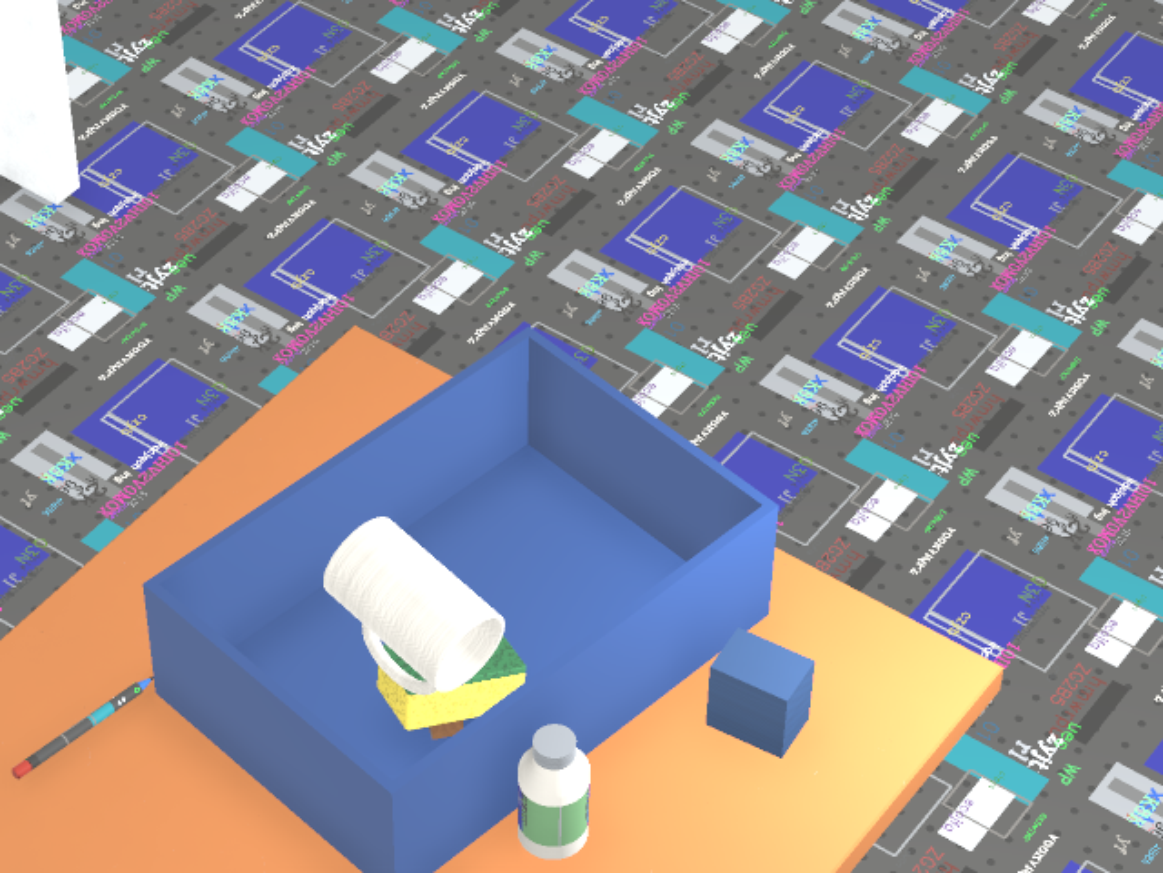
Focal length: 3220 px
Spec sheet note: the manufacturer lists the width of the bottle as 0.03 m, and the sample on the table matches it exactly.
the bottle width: 0.03 m
